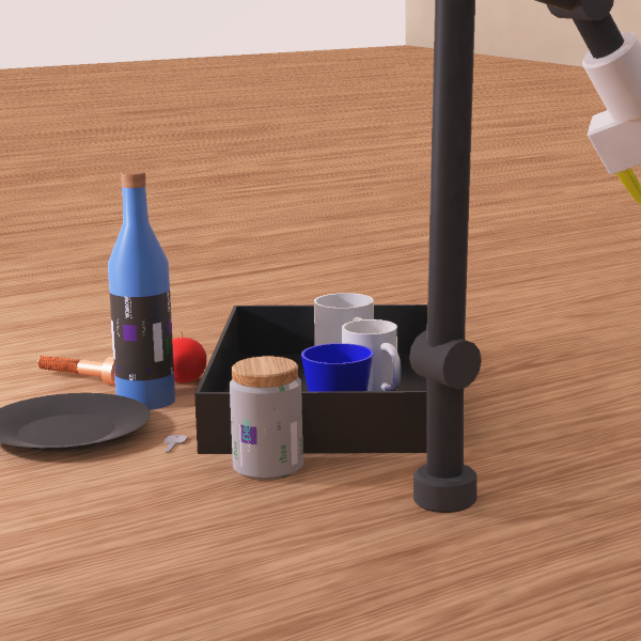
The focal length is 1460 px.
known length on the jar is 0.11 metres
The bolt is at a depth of 1.57 metres.
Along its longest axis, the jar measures 0.11 metres.
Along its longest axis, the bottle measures 0.24 metres.
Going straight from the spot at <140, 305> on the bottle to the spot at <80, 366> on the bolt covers 0.16 metres.
